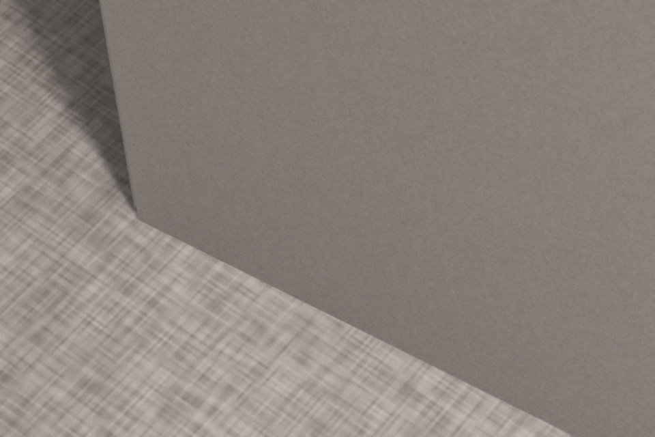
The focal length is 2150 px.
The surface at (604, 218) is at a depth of 57.5 cm.
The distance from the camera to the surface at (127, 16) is 63.1 cm.
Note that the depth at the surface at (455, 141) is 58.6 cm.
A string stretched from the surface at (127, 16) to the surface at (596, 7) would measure 17.1 cm.
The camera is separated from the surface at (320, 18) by 57.8 cm.
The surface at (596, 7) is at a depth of 51.2 cm.
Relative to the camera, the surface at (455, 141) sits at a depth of 58.6 cm.
